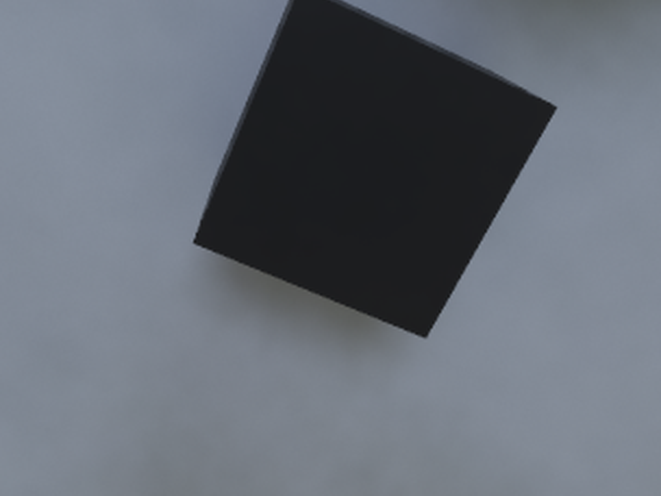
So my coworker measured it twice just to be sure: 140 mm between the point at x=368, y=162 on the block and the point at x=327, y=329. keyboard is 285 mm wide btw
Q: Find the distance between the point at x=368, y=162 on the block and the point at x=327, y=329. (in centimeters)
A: 14
